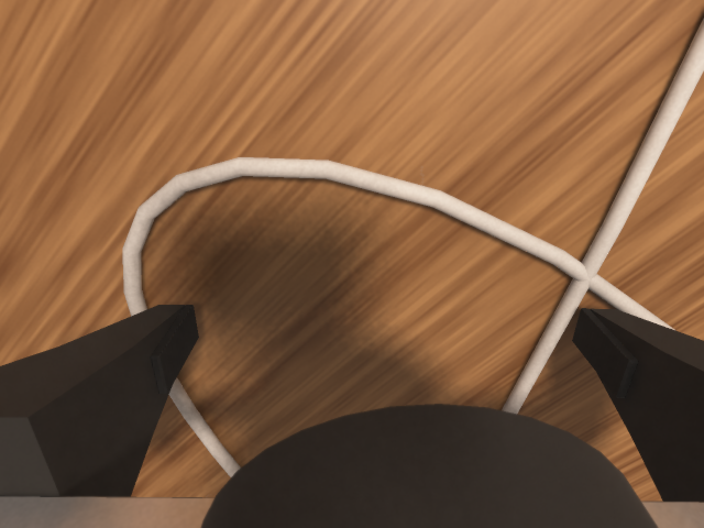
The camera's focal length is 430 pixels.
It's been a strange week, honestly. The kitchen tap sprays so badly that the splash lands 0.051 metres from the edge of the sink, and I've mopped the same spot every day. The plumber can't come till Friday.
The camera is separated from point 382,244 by 0.116 metres.
